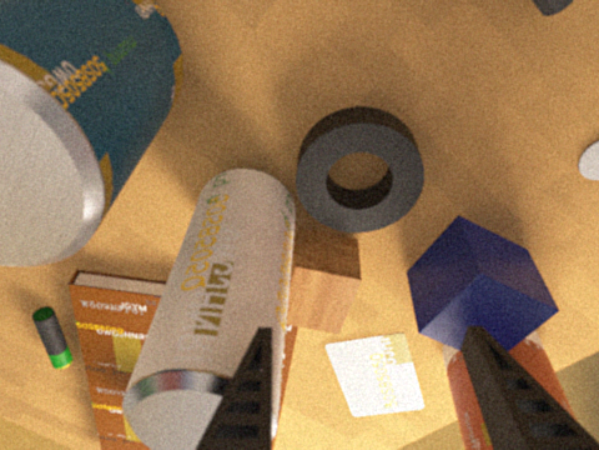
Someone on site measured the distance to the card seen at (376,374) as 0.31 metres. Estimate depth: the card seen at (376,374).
0.31 metres
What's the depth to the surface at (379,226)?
0.223 metres
